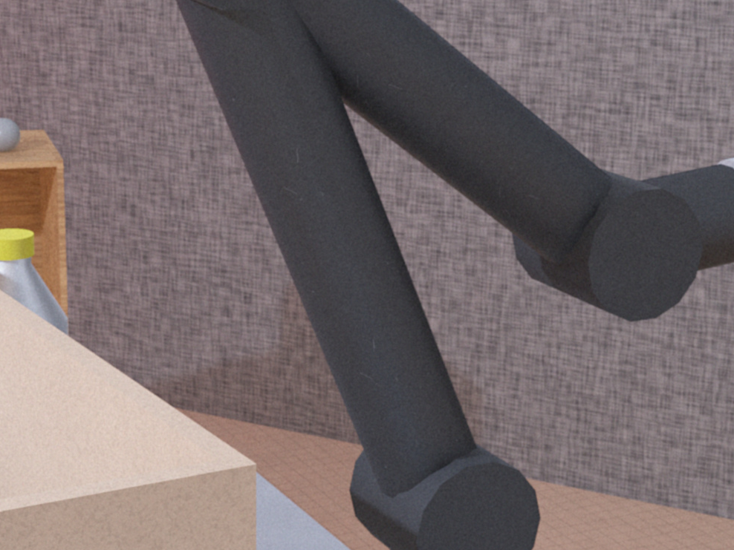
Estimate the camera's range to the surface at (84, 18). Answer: 414.9 centimeters
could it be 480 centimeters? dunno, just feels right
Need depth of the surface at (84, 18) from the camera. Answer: 414.9 centimeters
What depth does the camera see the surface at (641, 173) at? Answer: 357.3 centimeters
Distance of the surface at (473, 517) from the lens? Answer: 82.6 centimeters
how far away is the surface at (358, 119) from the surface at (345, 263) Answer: 309.3 centimeters
